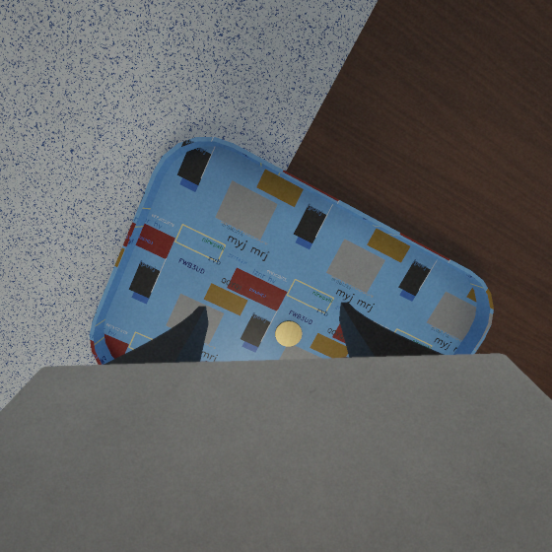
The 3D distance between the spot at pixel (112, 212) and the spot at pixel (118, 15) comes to 11.8 cm.
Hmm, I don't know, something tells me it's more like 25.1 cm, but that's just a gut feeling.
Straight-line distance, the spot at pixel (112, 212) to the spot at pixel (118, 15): 11.8 cm.
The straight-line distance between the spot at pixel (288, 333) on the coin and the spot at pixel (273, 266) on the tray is 5.1 cm.
